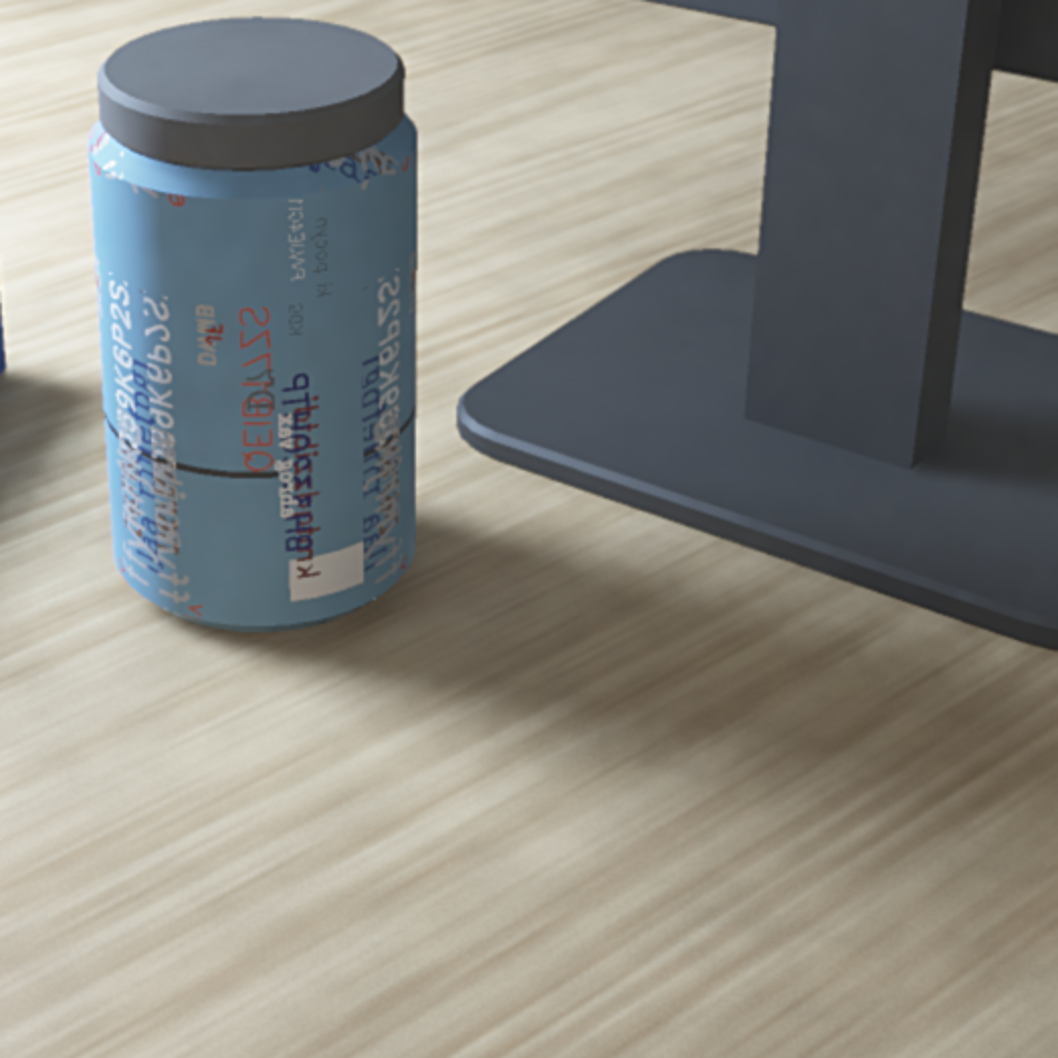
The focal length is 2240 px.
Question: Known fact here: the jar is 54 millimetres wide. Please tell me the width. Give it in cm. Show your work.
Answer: Physical size = 5.4 cm (as stated)
Answer: 5.4 cm
